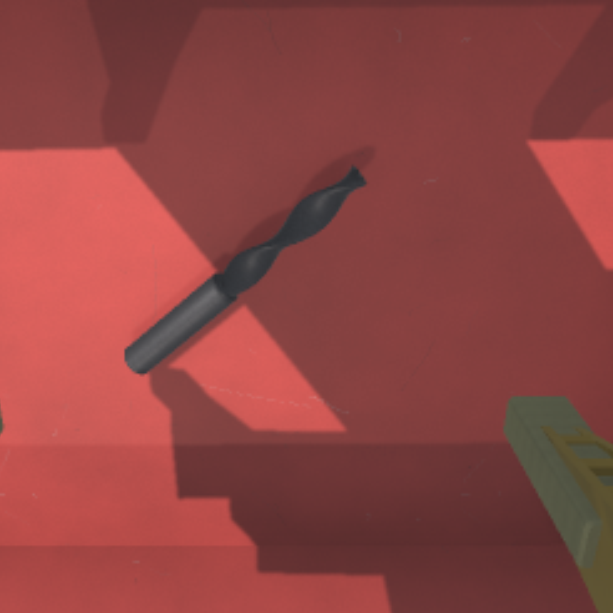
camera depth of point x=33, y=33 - 5in
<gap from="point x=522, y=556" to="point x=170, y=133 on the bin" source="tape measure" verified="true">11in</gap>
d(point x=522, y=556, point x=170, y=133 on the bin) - 11in
